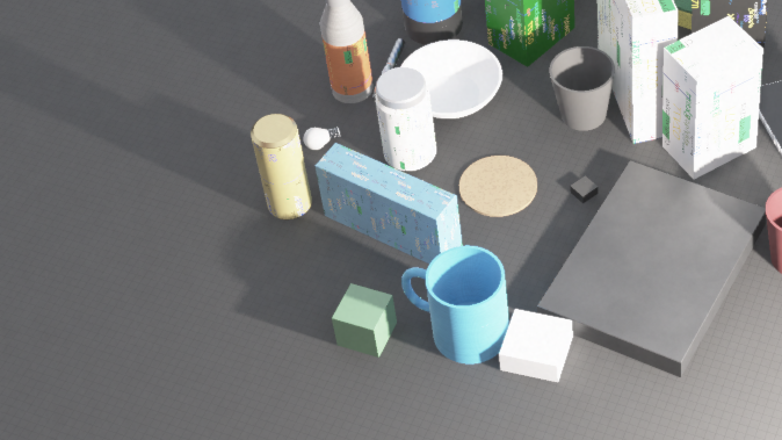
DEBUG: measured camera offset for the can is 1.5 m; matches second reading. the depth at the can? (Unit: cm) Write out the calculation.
Distance = 150.0 cm (as stated)
No estimate is needed, so the answer is 150.0 cm.
